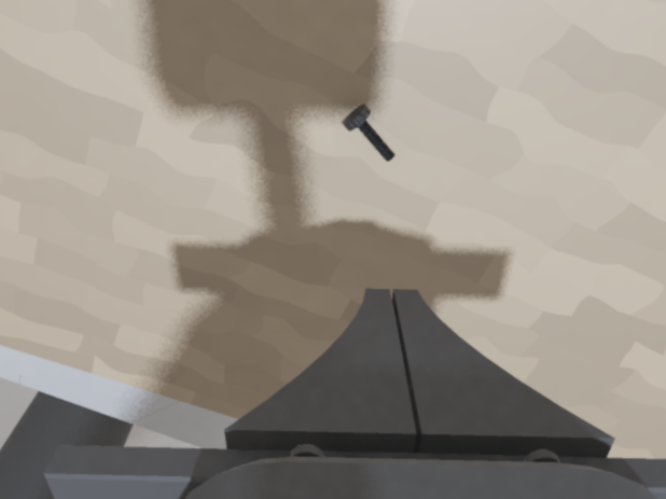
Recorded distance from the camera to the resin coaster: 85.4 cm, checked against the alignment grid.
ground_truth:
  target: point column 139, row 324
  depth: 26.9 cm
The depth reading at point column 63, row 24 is 19.3 cm.
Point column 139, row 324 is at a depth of 26.9 cm.
